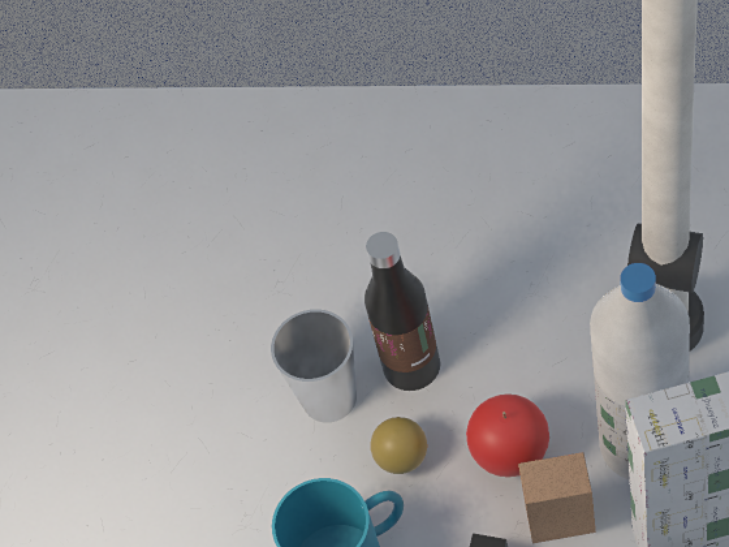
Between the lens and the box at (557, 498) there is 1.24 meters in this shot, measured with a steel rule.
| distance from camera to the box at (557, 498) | 1.24 meters |
